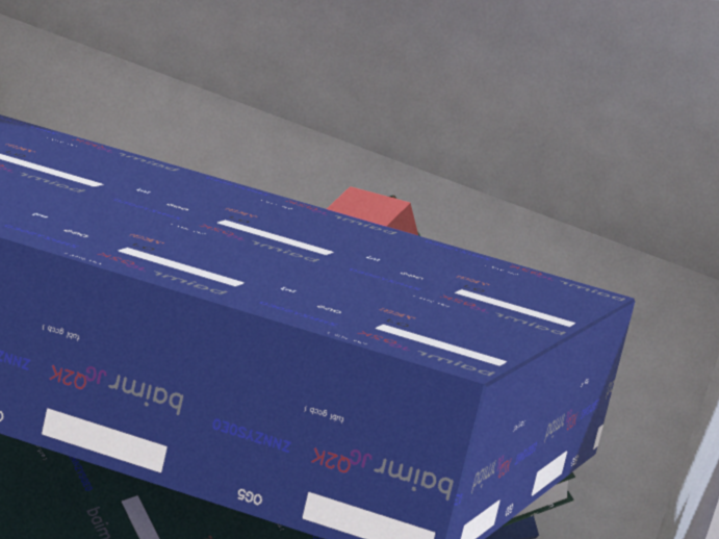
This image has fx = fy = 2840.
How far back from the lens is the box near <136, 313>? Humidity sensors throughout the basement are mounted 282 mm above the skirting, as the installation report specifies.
822 mm or so.
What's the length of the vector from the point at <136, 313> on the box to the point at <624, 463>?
They're about 395 mm apart.
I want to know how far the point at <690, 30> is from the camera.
Approximately 1059 mm.
